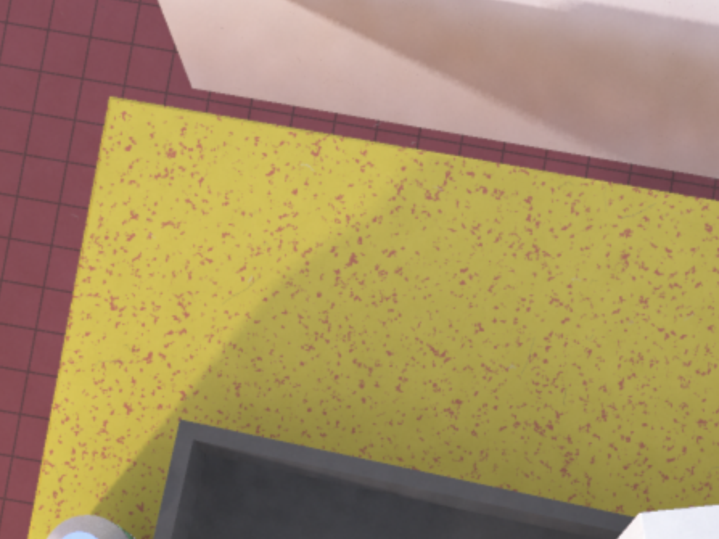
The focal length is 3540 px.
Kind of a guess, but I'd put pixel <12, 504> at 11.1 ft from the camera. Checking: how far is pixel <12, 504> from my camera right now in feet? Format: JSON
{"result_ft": 9.3}
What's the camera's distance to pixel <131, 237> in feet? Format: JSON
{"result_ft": 7.4}
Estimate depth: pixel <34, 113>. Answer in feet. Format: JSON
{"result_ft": 9.4}
